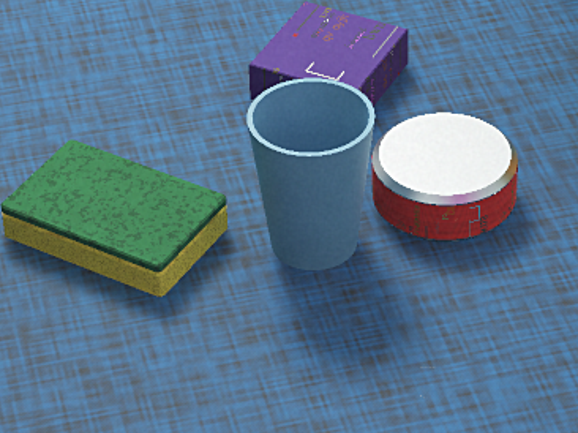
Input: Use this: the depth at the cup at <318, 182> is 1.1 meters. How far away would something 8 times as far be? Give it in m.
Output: 8.8 meters
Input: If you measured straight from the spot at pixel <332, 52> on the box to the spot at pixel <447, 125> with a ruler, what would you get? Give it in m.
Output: About 0.1 meters
